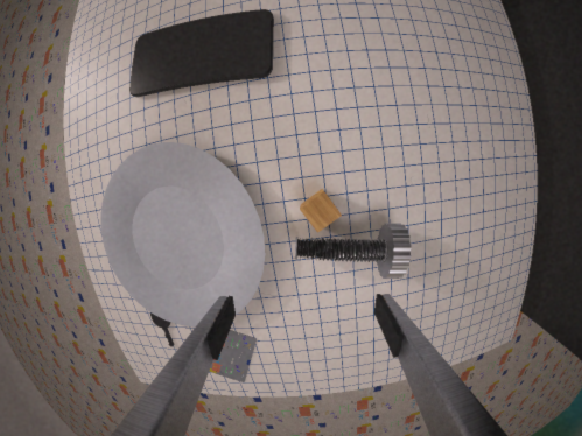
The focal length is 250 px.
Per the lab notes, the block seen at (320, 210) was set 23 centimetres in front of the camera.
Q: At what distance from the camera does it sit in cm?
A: 23 centimetres.
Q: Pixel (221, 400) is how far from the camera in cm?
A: 149.6 centimetres.
